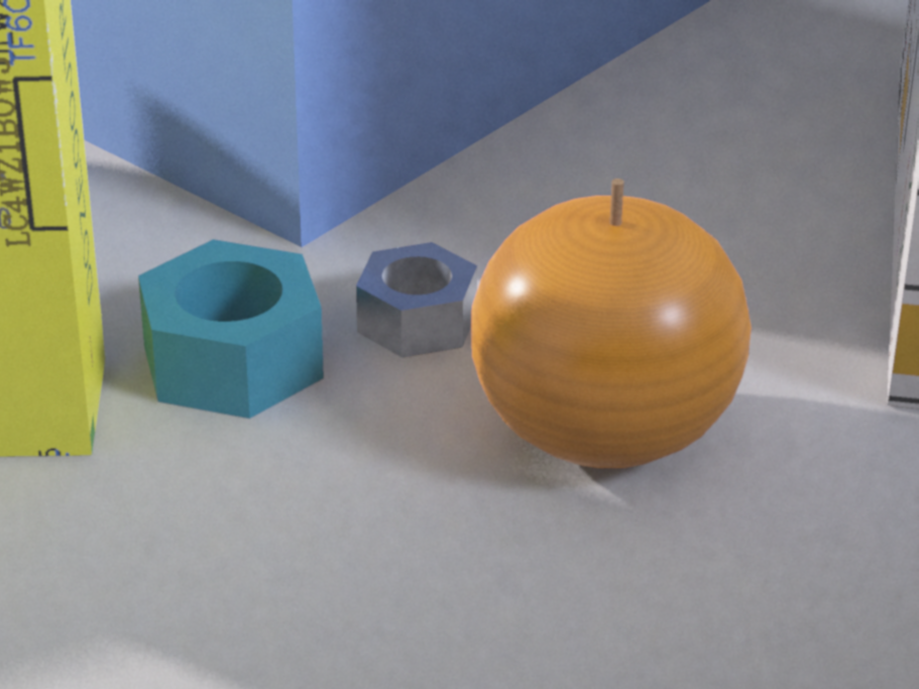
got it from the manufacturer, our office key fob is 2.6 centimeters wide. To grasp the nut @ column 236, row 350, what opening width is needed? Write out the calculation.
Distance from the camera ≈ 54.9 cm
Opposite edges: (144, 336), (321, 321)
Apparent span = sqrt((321 - 144)^2 + (336 - 321)^2) = 178 px
Focal length ≈ 2440 px
Real span = distance from the camera * apparent span / focal length = 54.9 * 178 / 2440 = 4.0 cm
